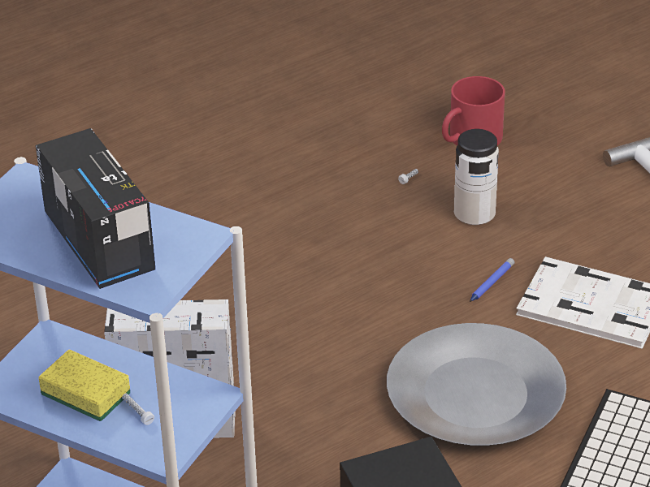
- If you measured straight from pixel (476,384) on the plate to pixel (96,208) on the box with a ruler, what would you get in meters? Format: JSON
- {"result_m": 0.8}
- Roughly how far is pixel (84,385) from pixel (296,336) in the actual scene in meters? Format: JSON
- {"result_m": 0.54}
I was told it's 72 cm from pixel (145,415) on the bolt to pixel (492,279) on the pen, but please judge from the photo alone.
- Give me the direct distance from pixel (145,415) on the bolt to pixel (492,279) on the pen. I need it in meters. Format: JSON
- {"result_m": 0.75}
